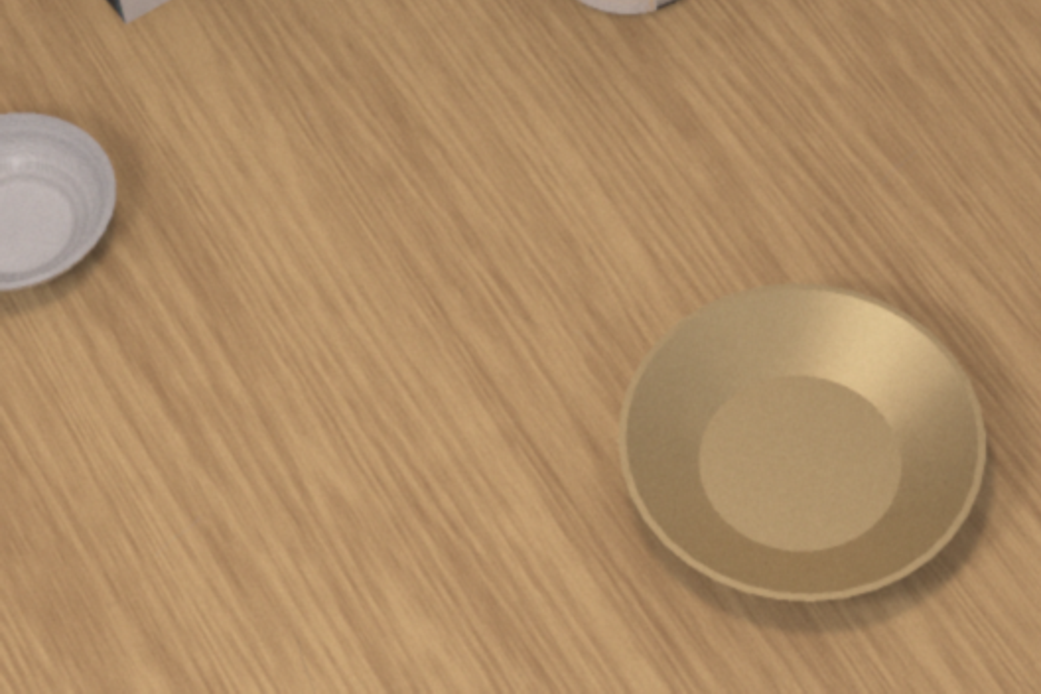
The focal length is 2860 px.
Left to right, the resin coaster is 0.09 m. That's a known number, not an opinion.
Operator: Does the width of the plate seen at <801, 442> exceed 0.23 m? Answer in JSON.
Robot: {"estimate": false}
